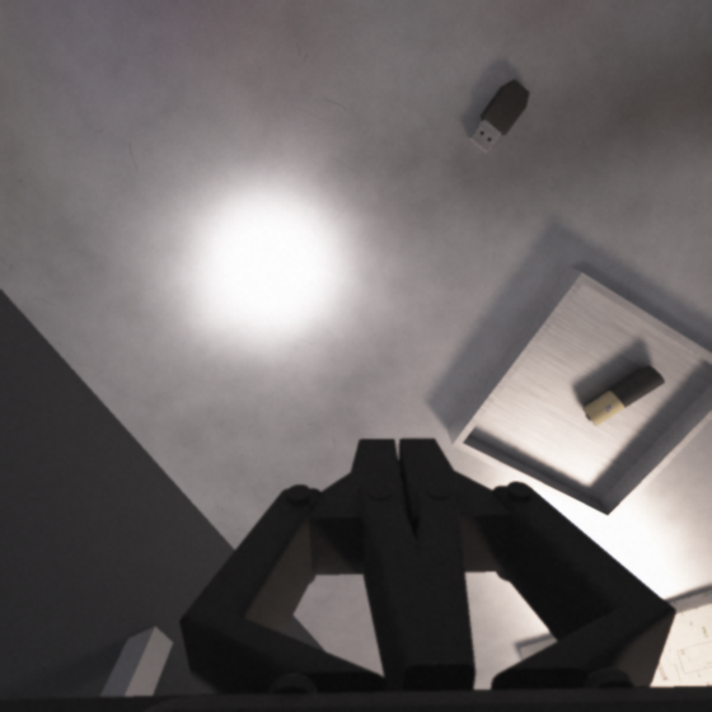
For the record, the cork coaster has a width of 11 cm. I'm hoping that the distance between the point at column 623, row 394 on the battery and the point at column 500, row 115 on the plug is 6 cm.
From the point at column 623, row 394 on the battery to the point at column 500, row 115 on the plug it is 19 cm.
